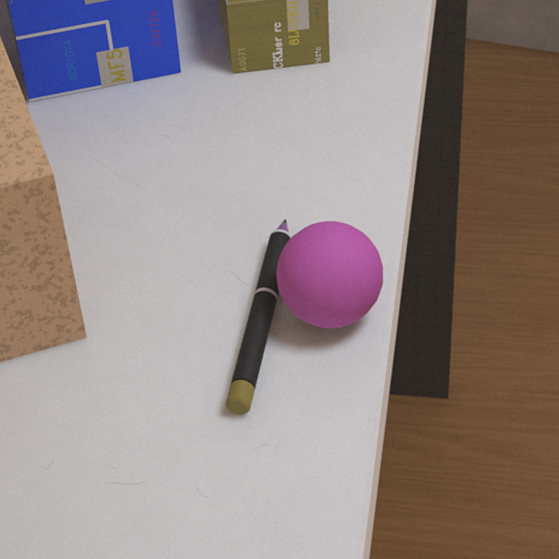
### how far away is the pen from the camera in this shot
50.4 cm

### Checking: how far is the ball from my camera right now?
48.8 cm

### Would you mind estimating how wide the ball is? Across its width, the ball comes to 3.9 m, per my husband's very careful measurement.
Roughly 3.9 cm. The 3.9 m figure must have the wrong number or unit.

